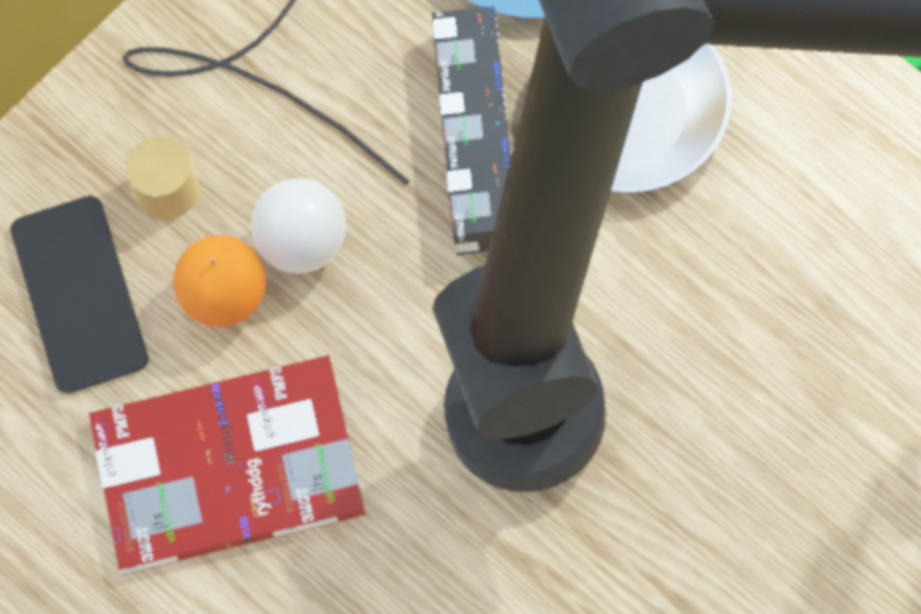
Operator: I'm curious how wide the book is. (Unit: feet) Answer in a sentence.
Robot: In reality, the book is 0.4 feet wide.
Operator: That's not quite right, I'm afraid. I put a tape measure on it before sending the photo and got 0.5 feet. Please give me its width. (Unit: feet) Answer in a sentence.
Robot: Width-wise, the book comes in at 0.5 feet.
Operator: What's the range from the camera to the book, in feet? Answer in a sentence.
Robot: Seen from the camera, the book lies at a depth of 11 feet.
